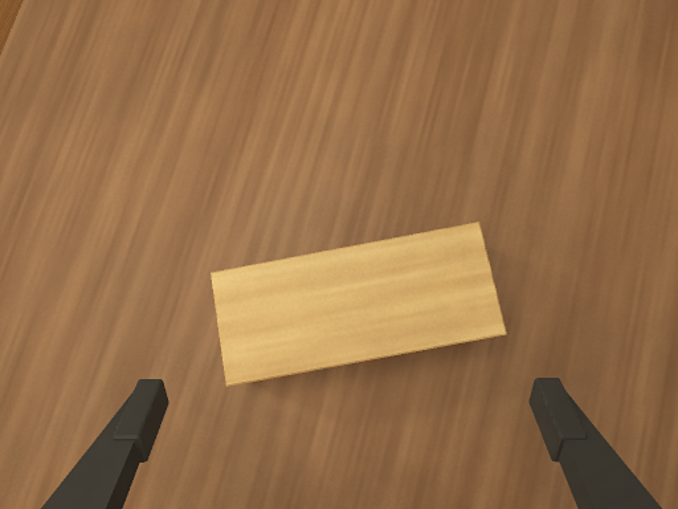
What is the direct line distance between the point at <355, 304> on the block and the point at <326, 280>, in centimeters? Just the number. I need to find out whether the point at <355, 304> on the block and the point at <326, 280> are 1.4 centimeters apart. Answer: 1.1
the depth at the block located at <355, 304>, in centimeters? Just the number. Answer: 14.5
